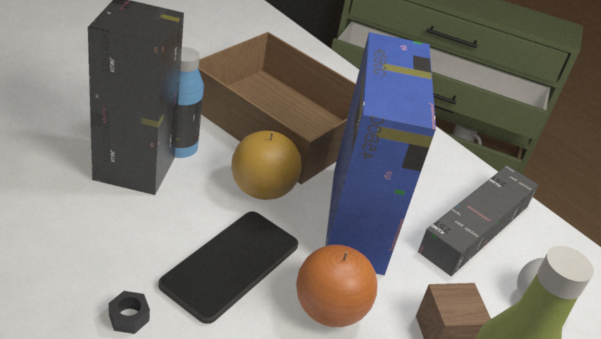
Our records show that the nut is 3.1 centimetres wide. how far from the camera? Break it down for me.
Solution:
Physical size ≈ 3.1 cm, as given
Opposite edges: (108, 312), (149, 312)
Apparent size = 149 - 108 = 41 px
Focal length ≈ 690 px
Distance from the camera = focal length * physical size / apparent size = 690 * 3.1 / 41 = 52.2 cm
